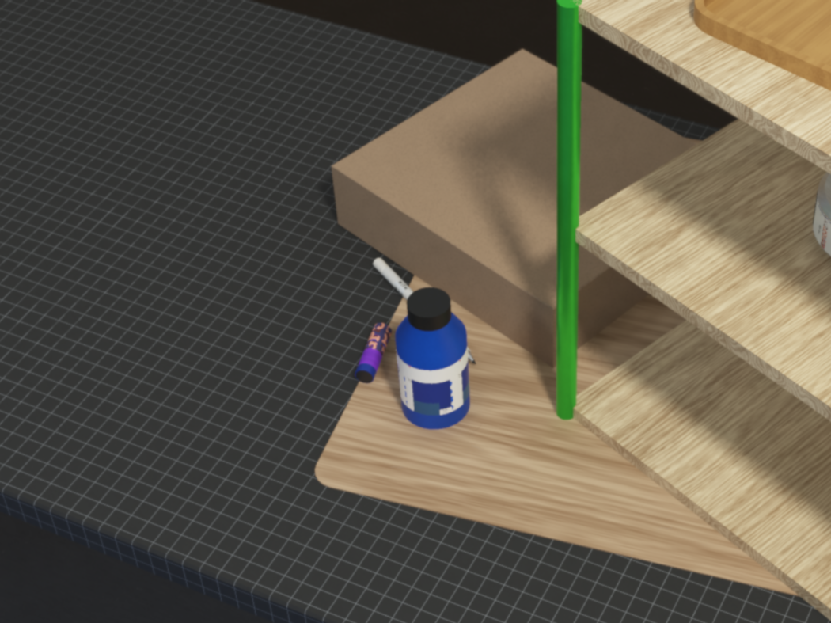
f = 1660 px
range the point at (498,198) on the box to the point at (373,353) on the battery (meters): 0.157
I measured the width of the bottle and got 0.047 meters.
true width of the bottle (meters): 0.047
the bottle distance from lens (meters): 1.111
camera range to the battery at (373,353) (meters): 1.192
